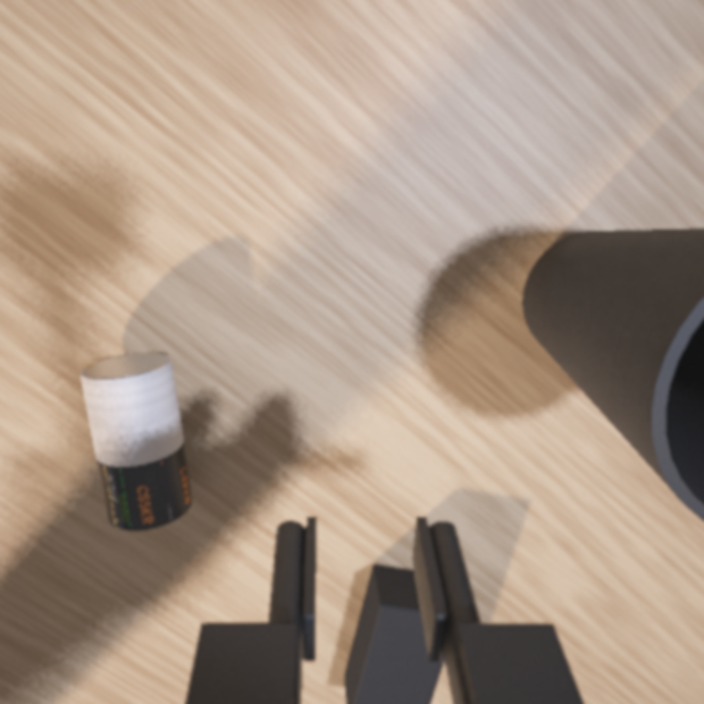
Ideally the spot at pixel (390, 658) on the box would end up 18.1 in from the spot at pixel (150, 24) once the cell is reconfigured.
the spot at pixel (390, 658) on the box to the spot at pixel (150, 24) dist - 10.3 in.
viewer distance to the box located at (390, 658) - 10 in.
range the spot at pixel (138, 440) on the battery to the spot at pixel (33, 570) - 4.1 in.
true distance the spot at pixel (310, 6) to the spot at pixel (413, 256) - 3.8 in.
